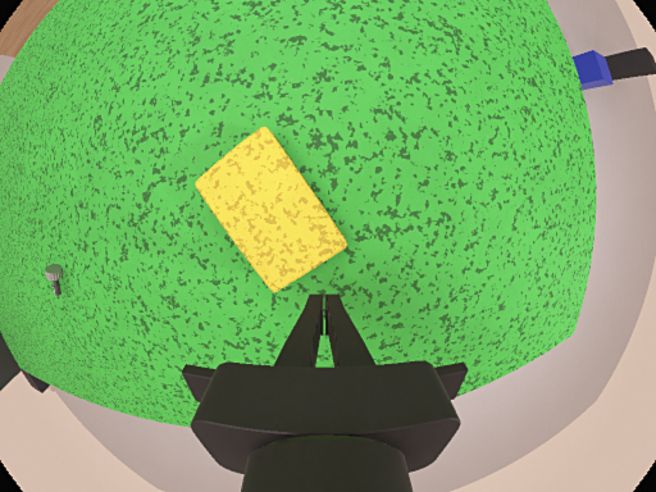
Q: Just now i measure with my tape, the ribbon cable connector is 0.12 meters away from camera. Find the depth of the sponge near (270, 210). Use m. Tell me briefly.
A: Roughly 0.154 meters.
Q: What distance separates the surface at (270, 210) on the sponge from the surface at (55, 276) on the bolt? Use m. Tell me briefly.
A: Approximately 0.322 meters.
